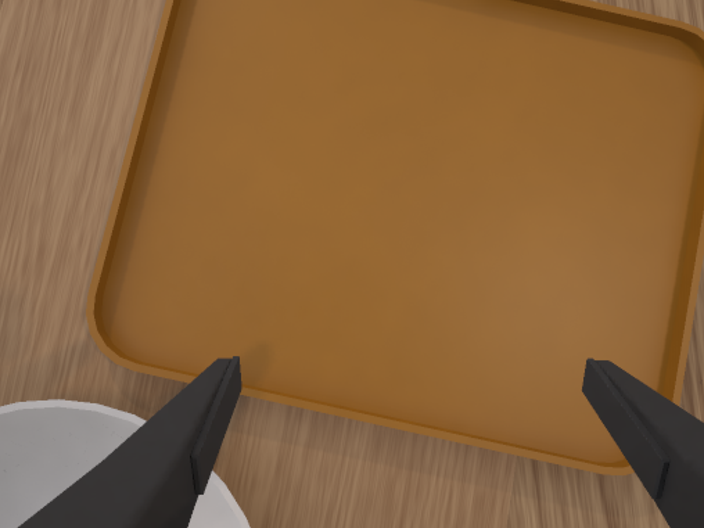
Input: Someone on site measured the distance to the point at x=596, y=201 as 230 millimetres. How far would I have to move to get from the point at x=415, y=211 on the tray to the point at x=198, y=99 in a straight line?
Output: Straight line: 100 millimetres.
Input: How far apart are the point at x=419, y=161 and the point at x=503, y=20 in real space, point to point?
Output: I get 71 millimetres.
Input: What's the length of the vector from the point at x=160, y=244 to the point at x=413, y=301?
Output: 104 millimetres
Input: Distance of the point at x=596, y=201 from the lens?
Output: The depth is 230 millimetres.
